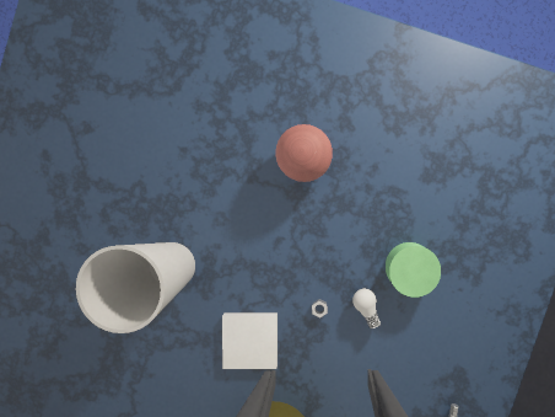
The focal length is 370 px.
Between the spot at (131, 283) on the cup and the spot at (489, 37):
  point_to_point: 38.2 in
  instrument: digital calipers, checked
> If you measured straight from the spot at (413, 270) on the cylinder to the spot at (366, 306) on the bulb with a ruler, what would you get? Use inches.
1.8 in
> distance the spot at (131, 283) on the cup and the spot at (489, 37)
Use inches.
38.2 in
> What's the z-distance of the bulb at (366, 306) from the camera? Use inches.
11 in
